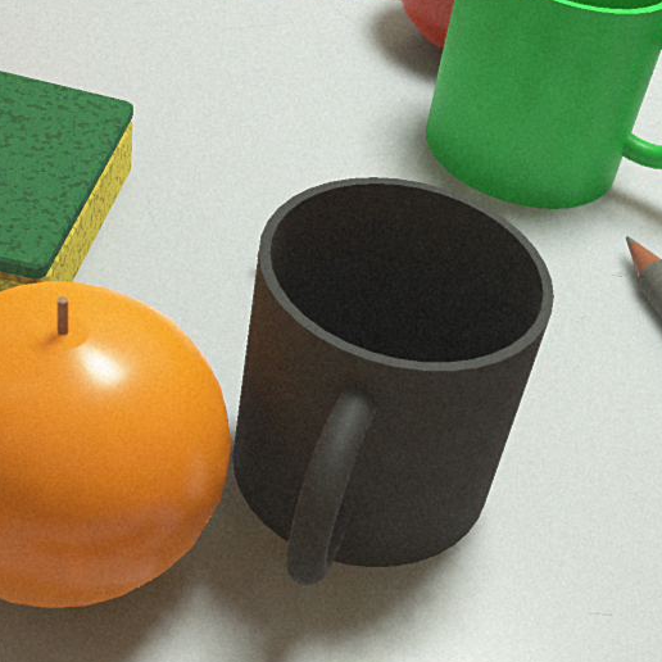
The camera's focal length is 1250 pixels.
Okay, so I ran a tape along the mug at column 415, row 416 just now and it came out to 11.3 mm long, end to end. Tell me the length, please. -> That 11.3 mm doesn't fit this picture. I'd estimate 11.3 centimeters.
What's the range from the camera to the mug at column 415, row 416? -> 32.1 centimeters
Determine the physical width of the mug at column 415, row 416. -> 7.6 centimeters
